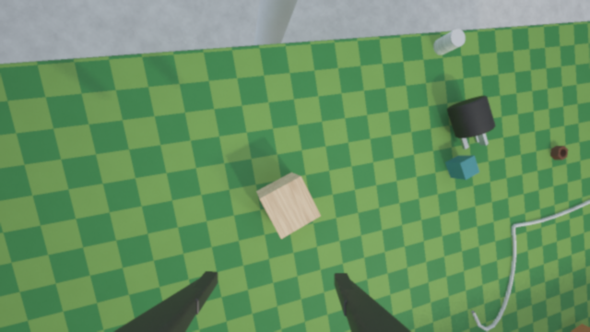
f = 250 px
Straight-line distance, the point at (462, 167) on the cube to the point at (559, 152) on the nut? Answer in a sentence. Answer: They're about 192 mm apart.
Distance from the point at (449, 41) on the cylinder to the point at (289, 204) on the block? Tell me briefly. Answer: Estimated: 279 mm.
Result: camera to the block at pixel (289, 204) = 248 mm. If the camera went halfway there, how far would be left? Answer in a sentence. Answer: It works out to 124 mm.
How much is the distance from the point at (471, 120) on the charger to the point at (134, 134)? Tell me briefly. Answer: 387 mm
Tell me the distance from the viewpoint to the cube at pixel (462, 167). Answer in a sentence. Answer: It's 320 mm away.
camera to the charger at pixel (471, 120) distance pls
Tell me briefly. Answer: 303 mm from the camera.
